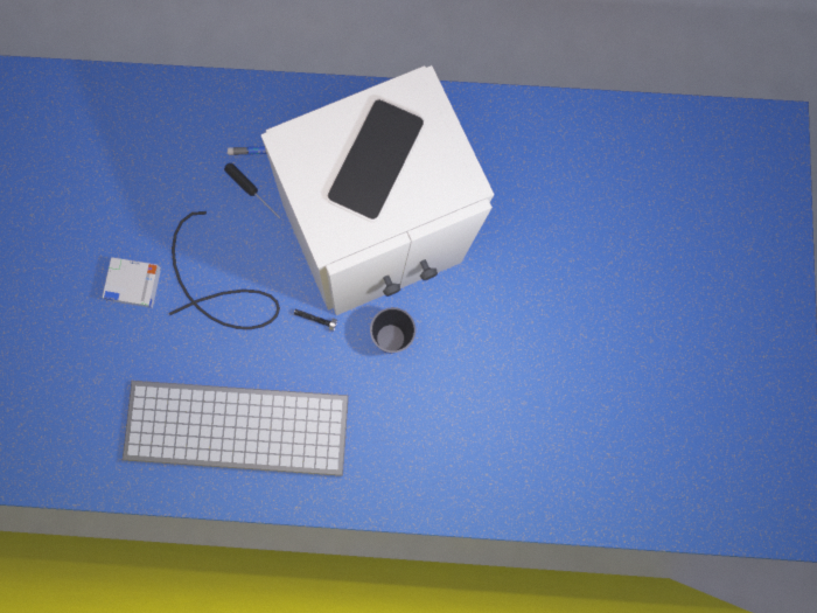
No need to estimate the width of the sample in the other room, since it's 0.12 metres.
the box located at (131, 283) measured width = 0.08 metres
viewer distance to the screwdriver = 1.3 metres
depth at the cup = 1.27 metres
